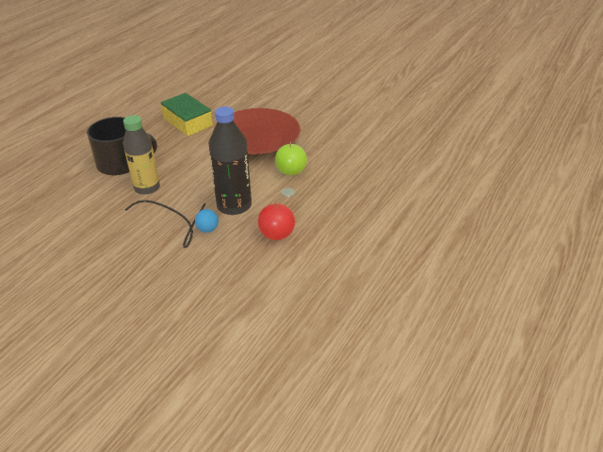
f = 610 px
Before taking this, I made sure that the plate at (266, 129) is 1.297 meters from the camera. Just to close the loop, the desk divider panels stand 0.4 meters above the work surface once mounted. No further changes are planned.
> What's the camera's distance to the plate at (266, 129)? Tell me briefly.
In camera coordinates, the plate at (266, 129) has a depth of 1.297 meters.
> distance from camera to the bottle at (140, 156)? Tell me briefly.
The bottle at (140, 156) has a depth from the camera of 1.082 meters.
